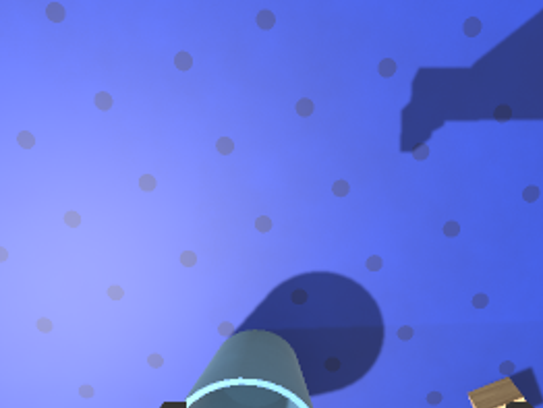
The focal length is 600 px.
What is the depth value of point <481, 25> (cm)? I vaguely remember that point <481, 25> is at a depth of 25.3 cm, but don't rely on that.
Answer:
31.4cm
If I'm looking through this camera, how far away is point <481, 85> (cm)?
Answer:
31.9cm
